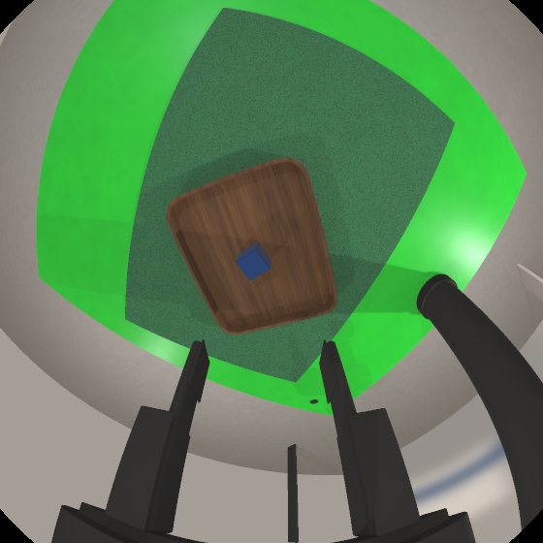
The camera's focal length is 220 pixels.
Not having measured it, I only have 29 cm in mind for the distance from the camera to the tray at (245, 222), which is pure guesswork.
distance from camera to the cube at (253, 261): 29 cm
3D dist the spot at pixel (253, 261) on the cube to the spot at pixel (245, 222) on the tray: 6 cm
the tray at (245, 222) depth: 30 cm
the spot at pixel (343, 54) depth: 19 cm
